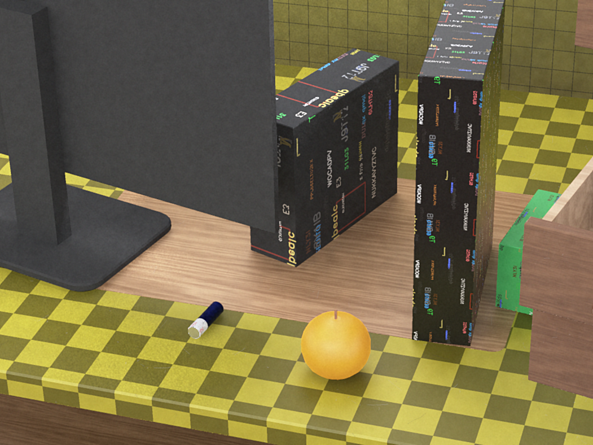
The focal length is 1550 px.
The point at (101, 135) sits 1.6 metres from the camera.
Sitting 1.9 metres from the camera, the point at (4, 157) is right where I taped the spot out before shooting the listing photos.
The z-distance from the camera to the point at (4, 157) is 1.9 metres.
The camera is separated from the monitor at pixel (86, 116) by 1.6 metres.
